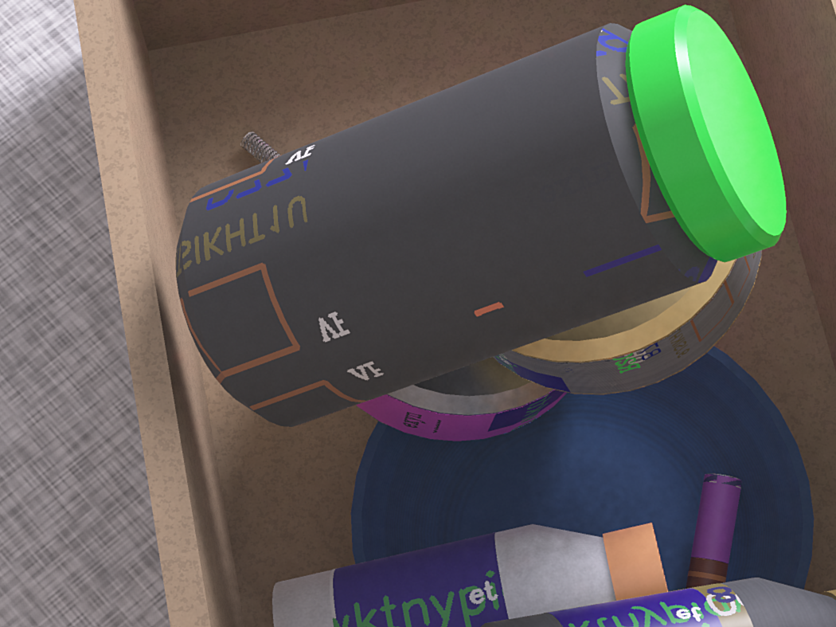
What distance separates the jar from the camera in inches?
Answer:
Roughly 20.5 in from the viewpoint.
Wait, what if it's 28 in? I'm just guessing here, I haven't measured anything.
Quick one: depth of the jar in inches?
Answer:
20.5 in from the camera.
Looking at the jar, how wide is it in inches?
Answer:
2.4 in wide.
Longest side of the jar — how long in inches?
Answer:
close to 5.7 in
